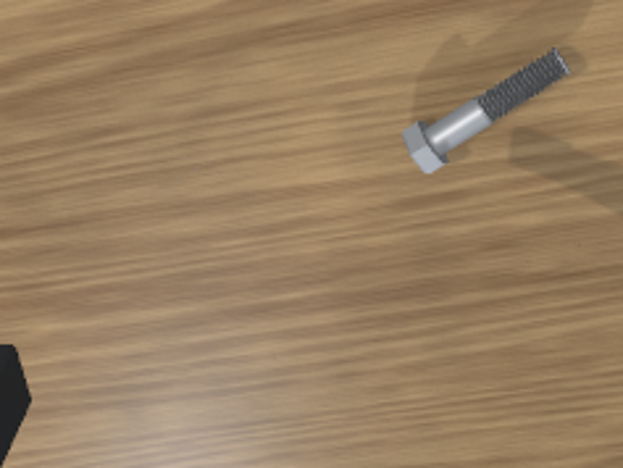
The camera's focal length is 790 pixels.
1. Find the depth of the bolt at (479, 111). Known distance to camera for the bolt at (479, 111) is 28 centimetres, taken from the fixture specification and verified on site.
28 centimetres
